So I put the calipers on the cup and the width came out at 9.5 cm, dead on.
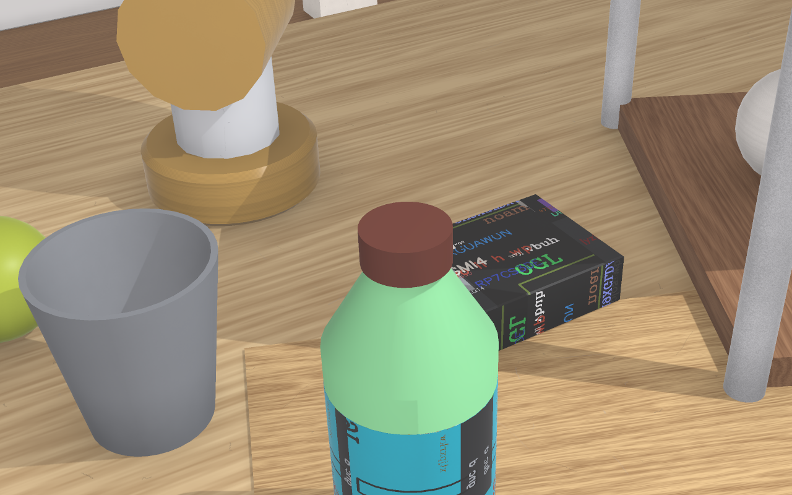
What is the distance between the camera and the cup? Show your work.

Physical span = 9.5 cm, as given
Edge pixels: (59, 367), (217, 289)
Span in the image = sqrt((217 - 59)**2 + (367 - 289)**2) = 176 px
Focal length ~ 1050 px
Distance = focal length * physical span / span in the image = 1050 * 9.5 / 176 = 56.7 cm
